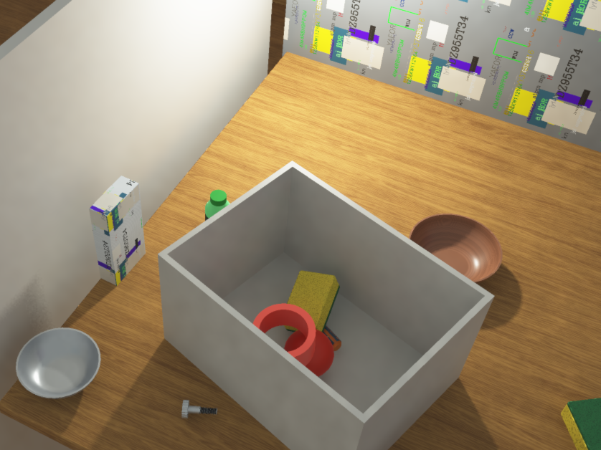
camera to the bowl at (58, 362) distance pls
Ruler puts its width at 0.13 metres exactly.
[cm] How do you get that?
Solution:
True span ≈ 13.0 cm (as stated)
Opposite edges: (16, 363), (100, 363)
Span in the image = 100 - 16 = 84 px
Focal length ≈ 800 px
Depth = focal length * true span / span in the image = 800 * 13.0 / 84 = 123.8 cm
